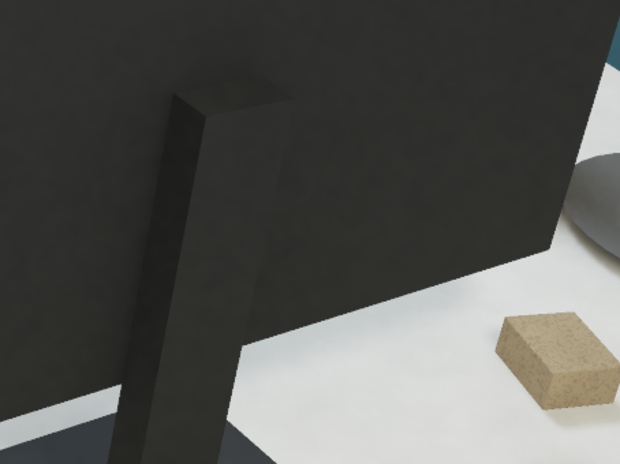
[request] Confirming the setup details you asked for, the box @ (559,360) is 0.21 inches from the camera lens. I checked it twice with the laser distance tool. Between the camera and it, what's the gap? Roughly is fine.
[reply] About 47 inches, going by the photo. Is 0.21 inches a typo?
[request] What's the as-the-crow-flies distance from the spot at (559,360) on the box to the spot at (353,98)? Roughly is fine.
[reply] 13 inches
